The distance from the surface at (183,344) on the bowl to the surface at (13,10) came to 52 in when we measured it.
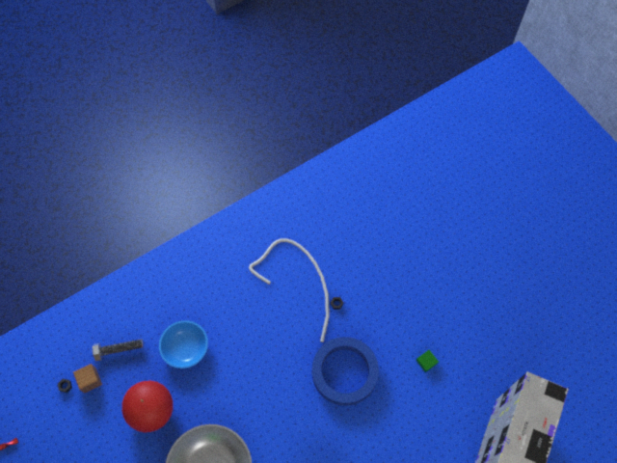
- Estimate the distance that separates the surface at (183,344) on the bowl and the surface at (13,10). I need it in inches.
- 52 in
